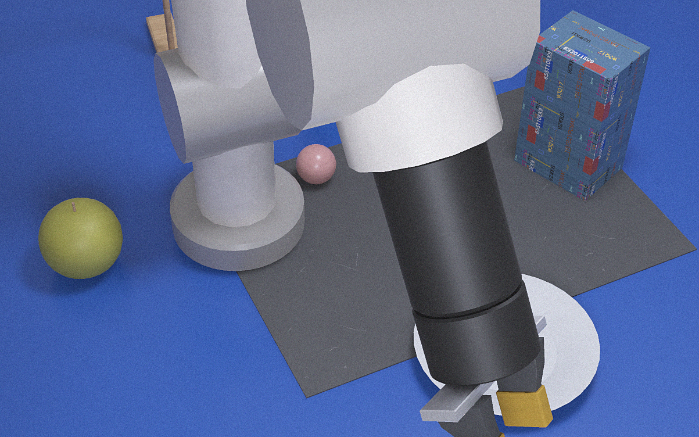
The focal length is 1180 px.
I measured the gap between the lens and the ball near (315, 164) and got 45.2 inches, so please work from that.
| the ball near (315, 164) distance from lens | 45.2 inches |
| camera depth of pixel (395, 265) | 43.3 inches |
